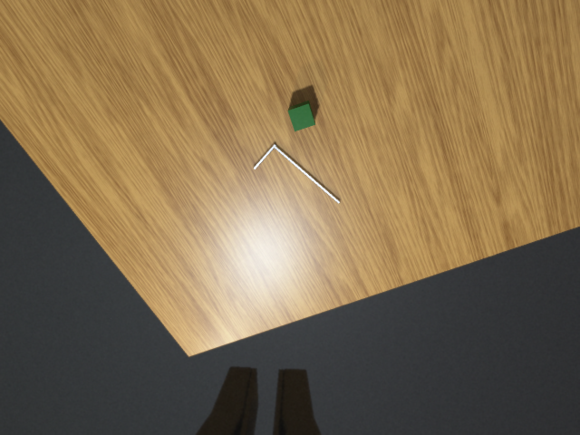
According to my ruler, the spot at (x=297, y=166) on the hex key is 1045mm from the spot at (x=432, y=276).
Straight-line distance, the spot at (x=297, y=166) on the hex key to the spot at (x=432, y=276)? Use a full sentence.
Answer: In the real scene, the spot at (x=297, y=166) on the hex key and the spot at (x=432, y=276) are separated by 1045mm, point to point.
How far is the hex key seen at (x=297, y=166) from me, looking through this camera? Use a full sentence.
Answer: The depth of the hex key seen at (x=297, y=166) is 320mm.
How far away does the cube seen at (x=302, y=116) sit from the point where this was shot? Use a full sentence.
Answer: The z-distance from the camera to the cube seen at (x=302, y=116) is 287mm.
